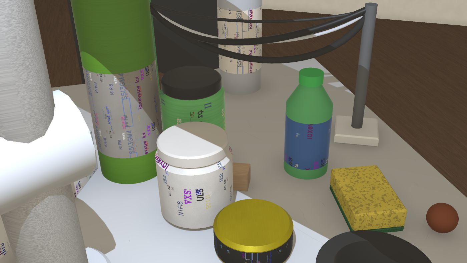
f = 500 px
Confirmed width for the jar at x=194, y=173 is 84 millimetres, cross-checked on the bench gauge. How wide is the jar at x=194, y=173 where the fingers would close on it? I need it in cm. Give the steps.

Real size = 8.4 cm (from the question)
There's nothing to calculate: the width is 8.4 cm.
